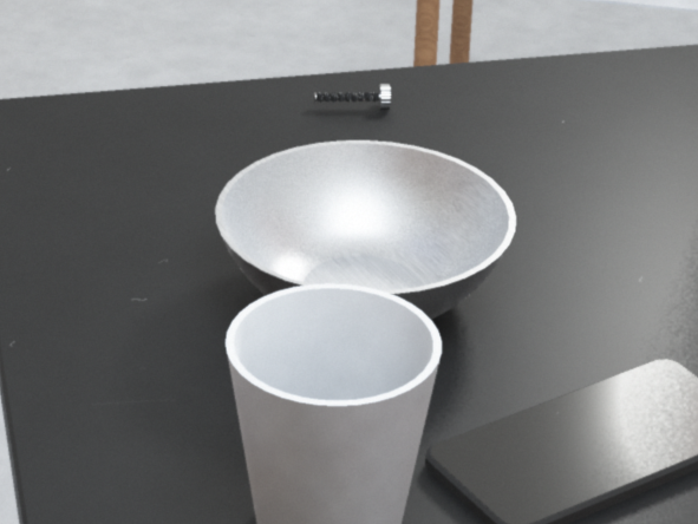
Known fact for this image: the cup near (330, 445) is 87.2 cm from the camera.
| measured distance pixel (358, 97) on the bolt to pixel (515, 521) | 41.5 cm |
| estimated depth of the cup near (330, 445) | 87.2 cm |
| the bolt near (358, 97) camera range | 128.7 cm |
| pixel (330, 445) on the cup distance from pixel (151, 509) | 12.3 cm |
